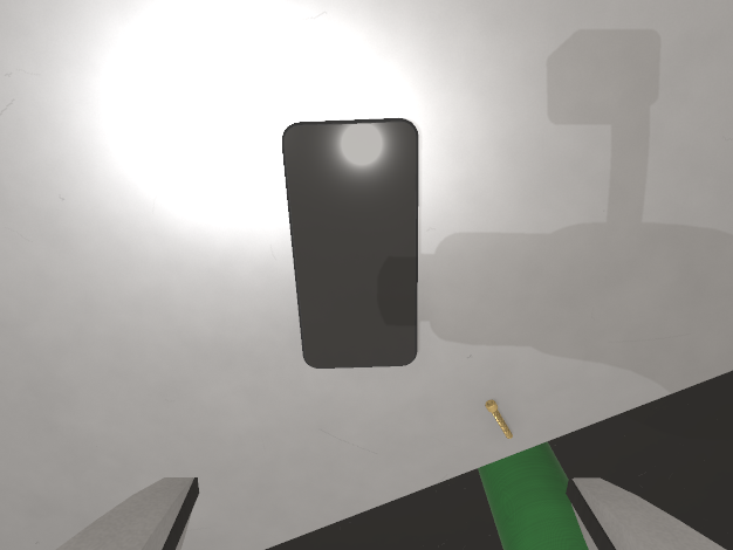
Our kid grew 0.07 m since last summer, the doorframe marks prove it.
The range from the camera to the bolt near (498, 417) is 0.31 m.
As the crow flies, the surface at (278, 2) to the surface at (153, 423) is 0.29 m.
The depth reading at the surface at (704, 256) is 0.27 m.
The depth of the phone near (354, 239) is 0.26 m.
